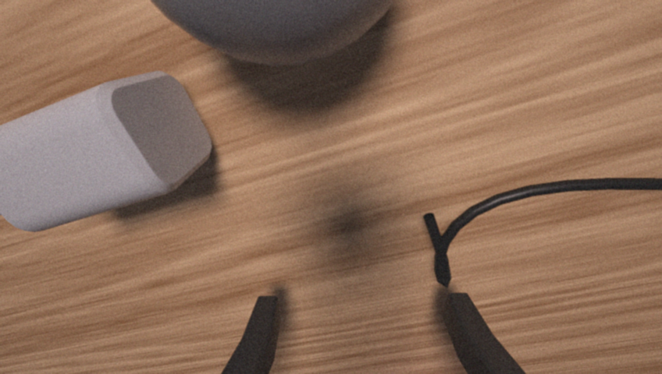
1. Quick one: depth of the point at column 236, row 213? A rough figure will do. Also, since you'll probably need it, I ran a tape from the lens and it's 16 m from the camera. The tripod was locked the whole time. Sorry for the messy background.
I think there's been a mix-up: it looks like 0.12 m, not 16 m.
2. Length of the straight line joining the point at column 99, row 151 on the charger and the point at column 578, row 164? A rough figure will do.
~0.14 m
